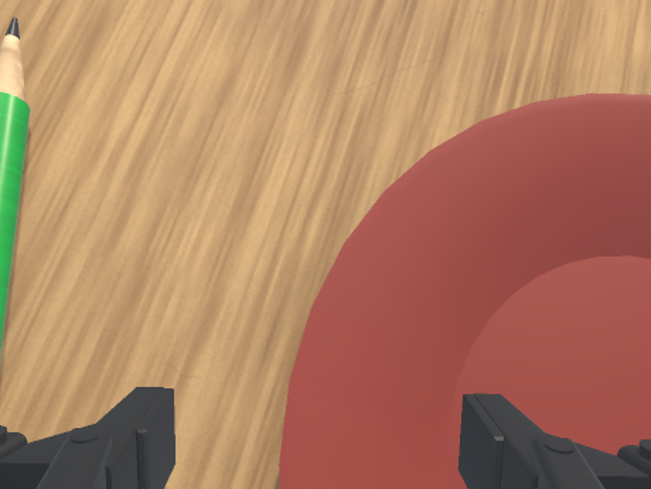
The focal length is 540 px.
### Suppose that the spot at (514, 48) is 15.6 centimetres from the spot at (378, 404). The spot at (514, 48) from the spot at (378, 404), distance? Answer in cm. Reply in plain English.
It comes to 15.6 centimetres.

